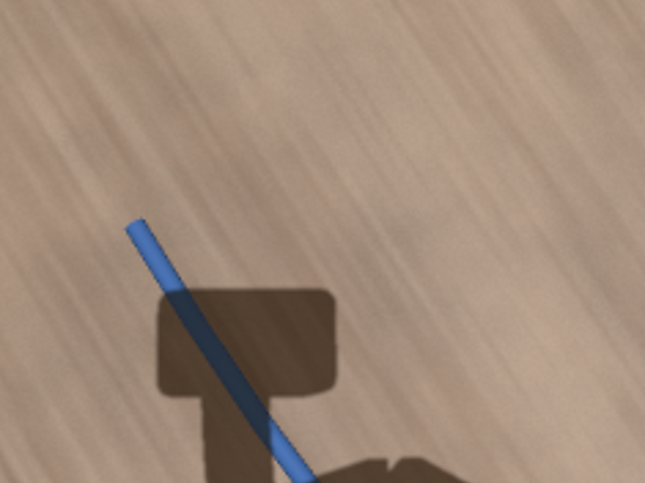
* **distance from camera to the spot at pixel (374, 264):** 0.23 metres
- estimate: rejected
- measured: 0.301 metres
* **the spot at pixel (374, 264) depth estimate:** 0.301 metres
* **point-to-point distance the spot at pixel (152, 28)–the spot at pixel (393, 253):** 0.109 metres
